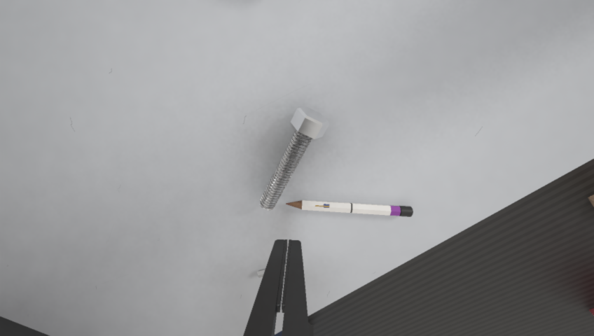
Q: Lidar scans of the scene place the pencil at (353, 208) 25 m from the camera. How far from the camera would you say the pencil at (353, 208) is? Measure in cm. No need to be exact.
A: It looks closer to 25 cm, so I'd double-check that 25 m.
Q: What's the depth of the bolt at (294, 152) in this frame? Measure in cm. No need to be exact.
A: 21 cm
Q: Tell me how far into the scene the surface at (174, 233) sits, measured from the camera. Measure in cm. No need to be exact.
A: 29 cm
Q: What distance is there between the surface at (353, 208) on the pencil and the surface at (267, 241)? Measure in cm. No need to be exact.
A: 11 cm
